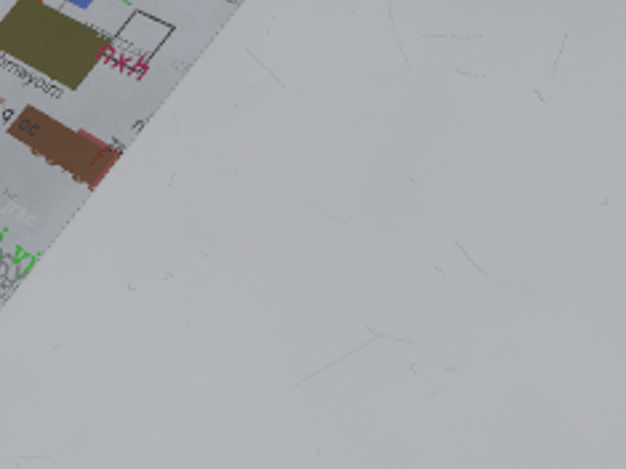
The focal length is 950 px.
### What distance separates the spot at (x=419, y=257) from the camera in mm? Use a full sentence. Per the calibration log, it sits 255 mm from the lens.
The depth of the spot at (x=419, y=257) is 255 mm.

